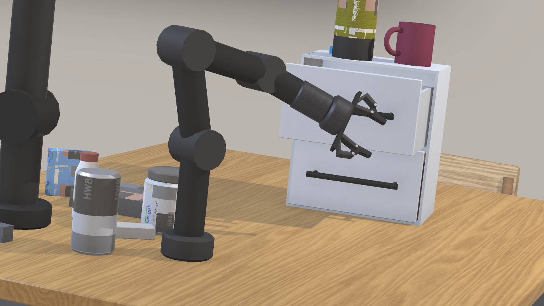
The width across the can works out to 6 cm.
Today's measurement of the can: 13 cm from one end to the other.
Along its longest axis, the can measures 13 cm.
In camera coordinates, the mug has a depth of 265 cm.
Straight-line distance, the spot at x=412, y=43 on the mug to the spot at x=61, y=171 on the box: 68 cm.
